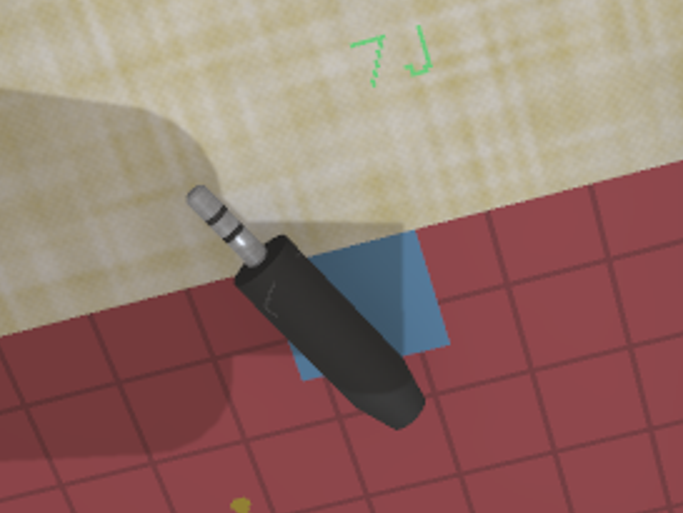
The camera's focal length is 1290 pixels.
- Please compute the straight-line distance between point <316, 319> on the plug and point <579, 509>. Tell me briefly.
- Around 2.3 in.
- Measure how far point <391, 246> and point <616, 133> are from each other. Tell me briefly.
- 1.4 in or so.
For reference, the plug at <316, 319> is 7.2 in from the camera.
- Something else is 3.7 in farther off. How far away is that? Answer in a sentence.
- That would be 10.9 in.
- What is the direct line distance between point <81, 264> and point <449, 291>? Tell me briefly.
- 2.1 in
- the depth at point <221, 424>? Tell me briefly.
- 8 in.
